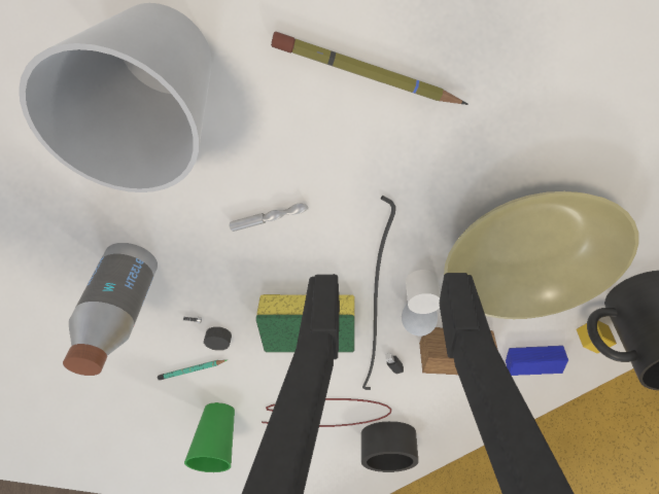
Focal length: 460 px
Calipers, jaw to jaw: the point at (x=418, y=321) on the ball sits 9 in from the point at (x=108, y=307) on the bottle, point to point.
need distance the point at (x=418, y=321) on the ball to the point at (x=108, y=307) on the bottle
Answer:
9 in.
